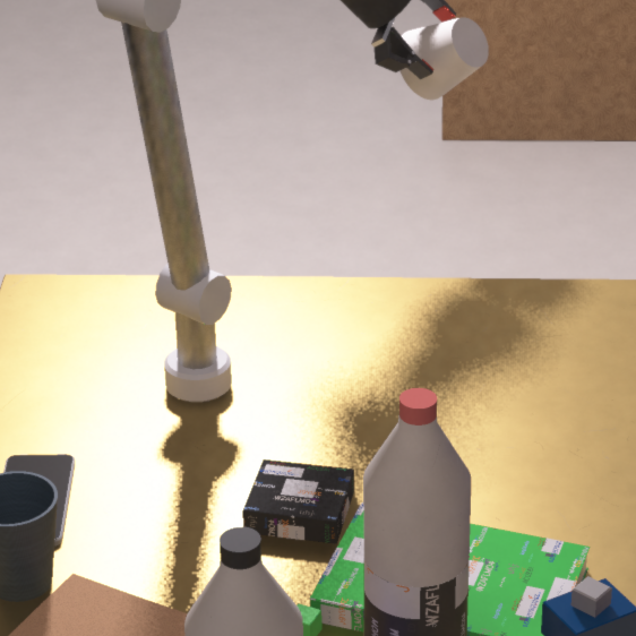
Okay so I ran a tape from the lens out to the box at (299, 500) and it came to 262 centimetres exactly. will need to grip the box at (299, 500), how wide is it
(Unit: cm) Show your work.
Distance ≈ 262.0 cm, as given
Edges: (249, 495), (347, 506)
Span in pixels = √((347 − 249)² + (506 − 495)²) = 99 px
Focal length ≈ 2040 px
Real span = distance × span in pixels / focal length = 262.0 × 99 / 2040 = 12.7 cm
